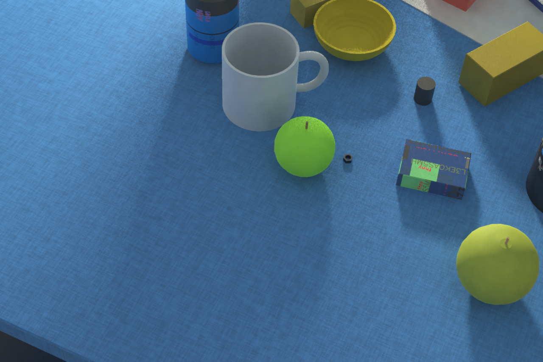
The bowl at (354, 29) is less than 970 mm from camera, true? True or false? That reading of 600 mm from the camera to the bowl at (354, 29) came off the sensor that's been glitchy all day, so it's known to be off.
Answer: false
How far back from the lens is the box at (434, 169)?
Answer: The camera is 1056 mm from the box at (434, 169).
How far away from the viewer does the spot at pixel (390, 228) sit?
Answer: I'd estimate 1033 mm.
